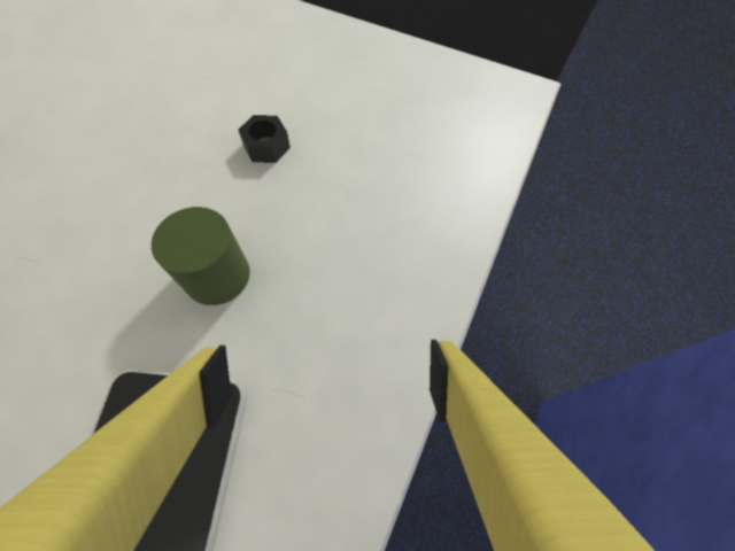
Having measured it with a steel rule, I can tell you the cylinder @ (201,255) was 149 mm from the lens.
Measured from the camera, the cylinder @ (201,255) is 149 mm away.
